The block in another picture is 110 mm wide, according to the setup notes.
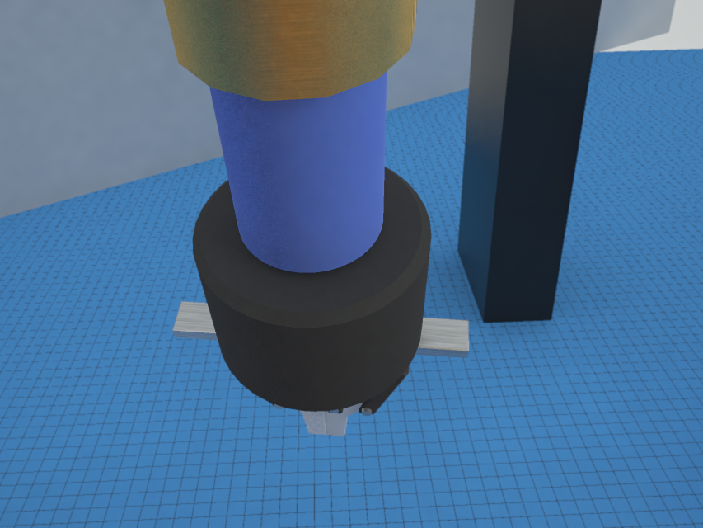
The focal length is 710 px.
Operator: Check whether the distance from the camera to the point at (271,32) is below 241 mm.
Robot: yes
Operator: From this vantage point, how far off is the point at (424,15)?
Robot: 3264 mm
